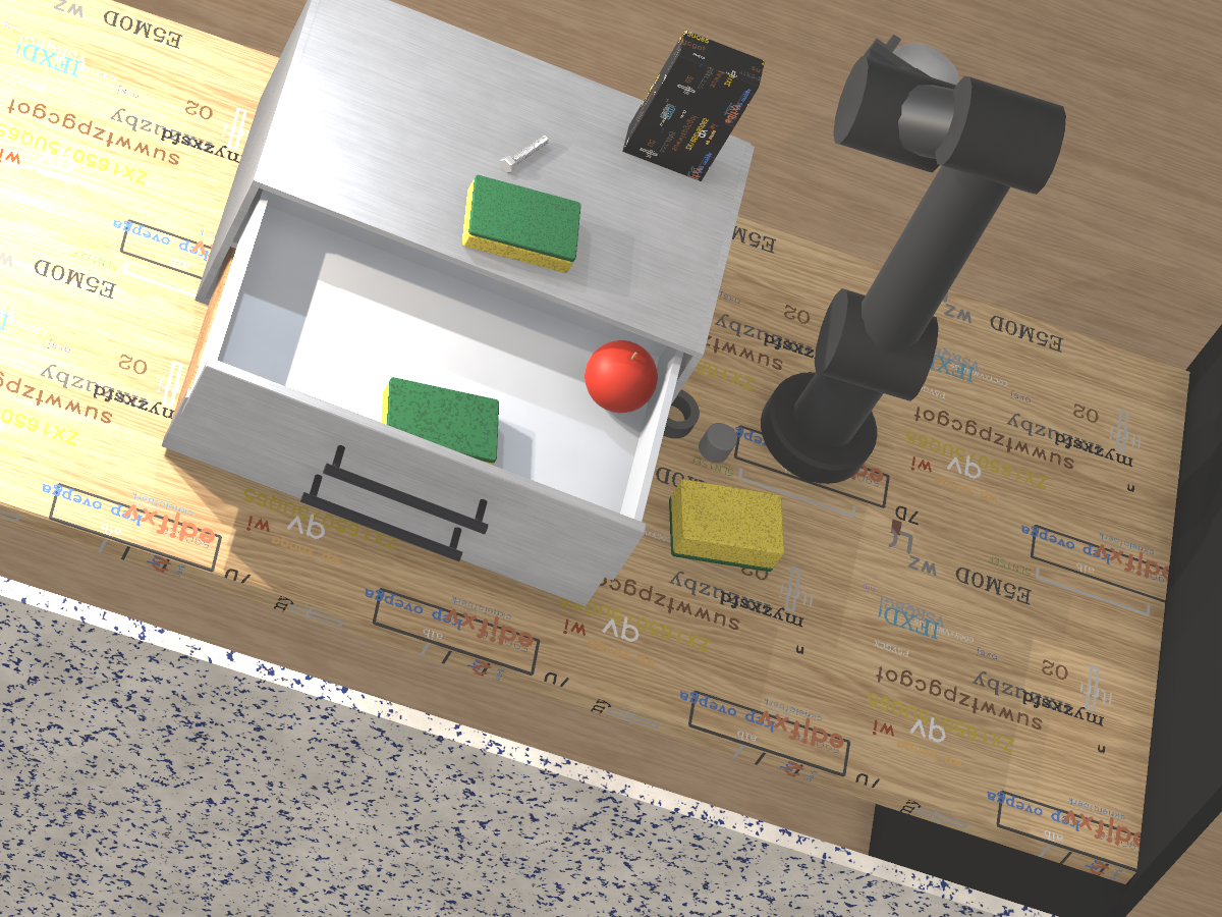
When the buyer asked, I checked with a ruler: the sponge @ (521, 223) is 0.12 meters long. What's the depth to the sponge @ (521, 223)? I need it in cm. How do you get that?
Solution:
Real size ≈ 12.0 cm (as stated)
Endpoints: (466, 209), (576, 238)
Apparent size = √((576 − 466)² + (238 − 209)²) = 114 px
Focal length ≈ 5130 px
Distance = focal length × real size ÷ apparent size = 5130 × 12.0 ÷ 114 = 540.0 cm
